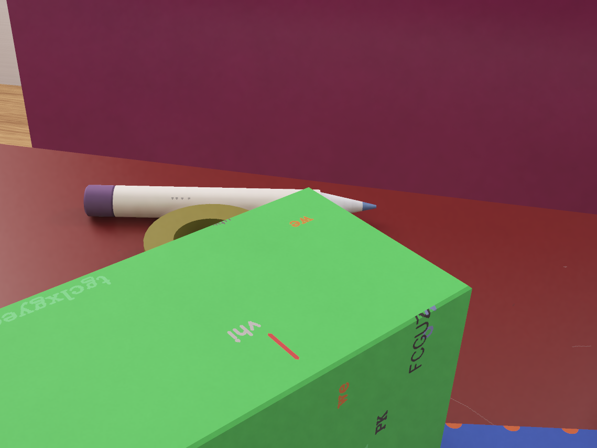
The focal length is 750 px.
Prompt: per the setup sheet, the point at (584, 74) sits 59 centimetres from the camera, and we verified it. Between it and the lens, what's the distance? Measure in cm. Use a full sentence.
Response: Relative to the camera, the point at (584, 74) sits at a depth of 59 centimetres.

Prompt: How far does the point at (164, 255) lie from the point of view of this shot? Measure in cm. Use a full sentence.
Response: The point at (164, 255) is at a depth of 21 centimetres.

